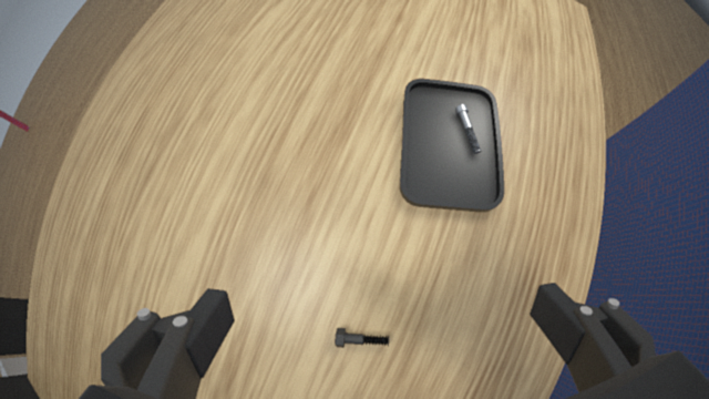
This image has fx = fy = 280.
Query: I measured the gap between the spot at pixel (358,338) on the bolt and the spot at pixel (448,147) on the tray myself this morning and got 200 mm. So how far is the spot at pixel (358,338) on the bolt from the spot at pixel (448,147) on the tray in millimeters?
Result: 200 mm
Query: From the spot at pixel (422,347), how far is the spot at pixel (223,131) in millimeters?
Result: 315 mm
